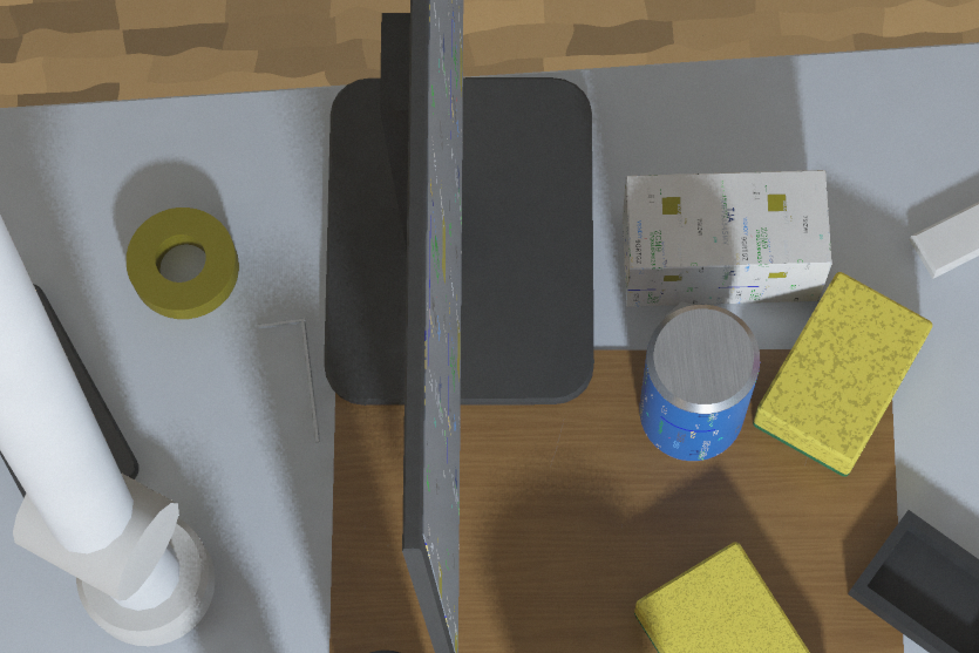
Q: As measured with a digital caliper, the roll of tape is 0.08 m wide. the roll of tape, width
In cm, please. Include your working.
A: True size = 8.0 cm, as given
So the width is 8.0 cm.
